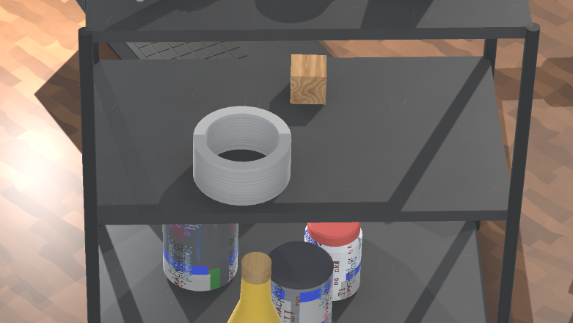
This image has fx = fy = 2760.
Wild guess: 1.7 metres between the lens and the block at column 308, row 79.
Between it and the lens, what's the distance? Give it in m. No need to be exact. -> 2.9 metres.
